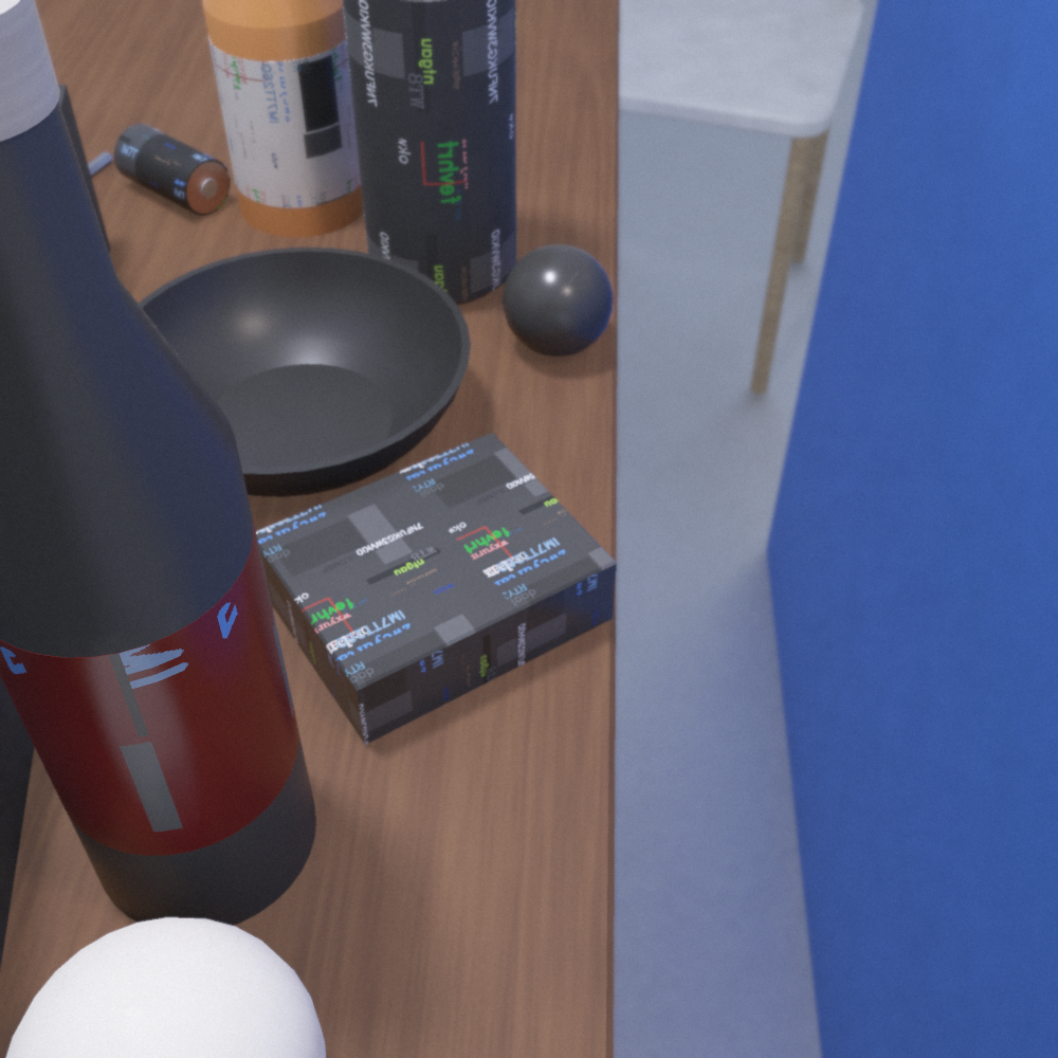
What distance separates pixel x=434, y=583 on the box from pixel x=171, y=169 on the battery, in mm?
About 280 mm
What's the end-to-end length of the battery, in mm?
About 56 mm
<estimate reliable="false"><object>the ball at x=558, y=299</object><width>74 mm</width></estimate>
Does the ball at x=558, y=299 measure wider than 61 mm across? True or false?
False
